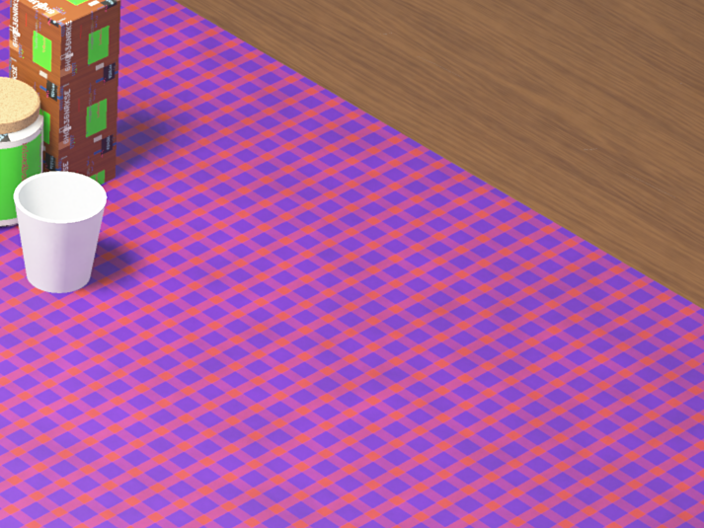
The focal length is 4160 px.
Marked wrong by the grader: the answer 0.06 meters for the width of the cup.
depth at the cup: 3.69 meters
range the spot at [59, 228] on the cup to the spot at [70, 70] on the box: 0.17 meters
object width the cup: 0.07 meters
